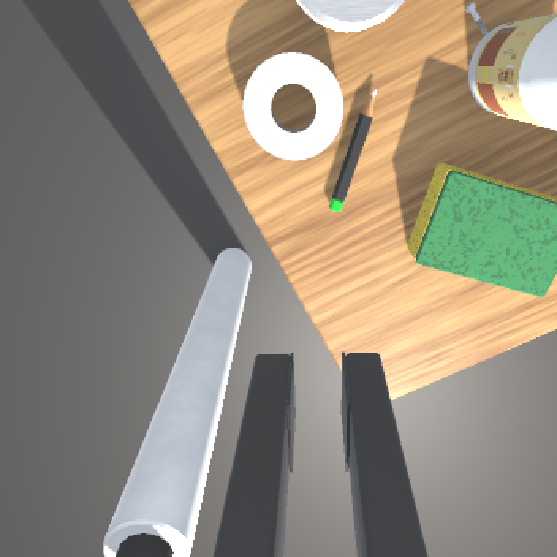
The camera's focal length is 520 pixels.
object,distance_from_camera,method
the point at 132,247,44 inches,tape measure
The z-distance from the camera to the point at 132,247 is 44 inches.
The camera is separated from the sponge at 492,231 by 13 inches.
